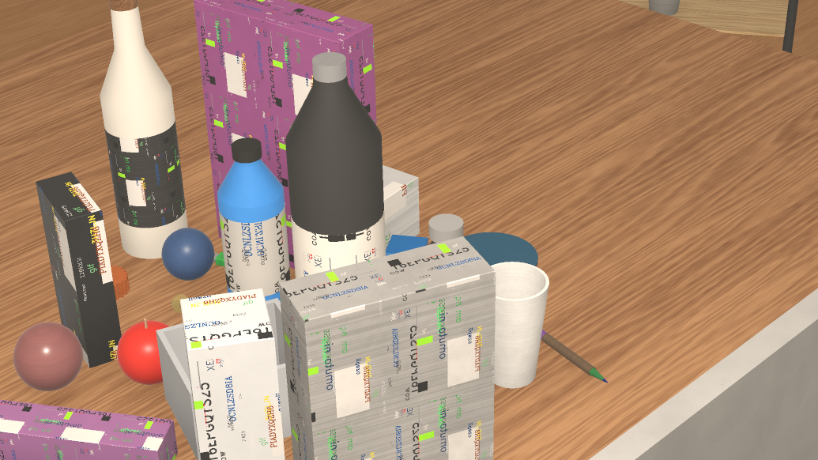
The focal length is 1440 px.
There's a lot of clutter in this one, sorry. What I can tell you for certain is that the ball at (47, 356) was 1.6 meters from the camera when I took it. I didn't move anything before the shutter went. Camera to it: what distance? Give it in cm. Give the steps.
Distance from the camera ≈ 160.0 cm (from the question)
There's nothing to calculate: the depth is 160.0 cm.
